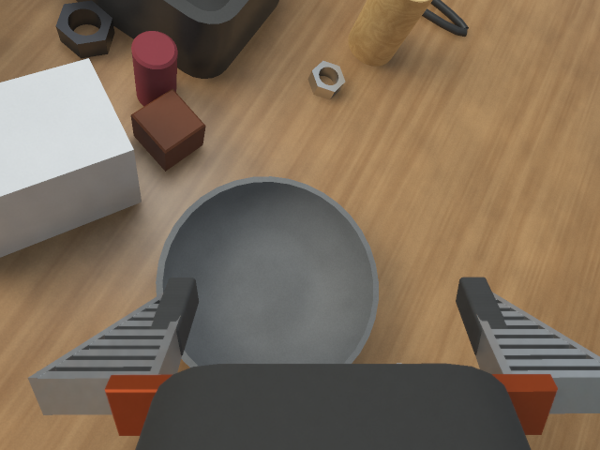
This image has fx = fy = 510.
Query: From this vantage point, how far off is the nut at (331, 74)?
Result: Close to 32.4 cm.
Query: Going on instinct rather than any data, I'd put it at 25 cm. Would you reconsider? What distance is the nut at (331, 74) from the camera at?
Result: Depth: 32.4 cm.
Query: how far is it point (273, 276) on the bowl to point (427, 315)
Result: About 9.6 cm, straight-line.
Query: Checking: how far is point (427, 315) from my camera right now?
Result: It's about 30 cm away.
